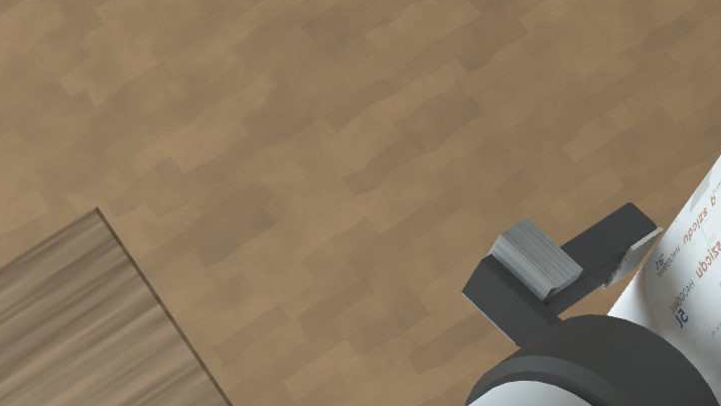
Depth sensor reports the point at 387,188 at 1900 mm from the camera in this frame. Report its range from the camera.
1900 mm from the camera.
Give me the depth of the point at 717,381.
It's 557 mm away.
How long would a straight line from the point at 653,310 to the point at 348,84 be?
I get 1385 mm.
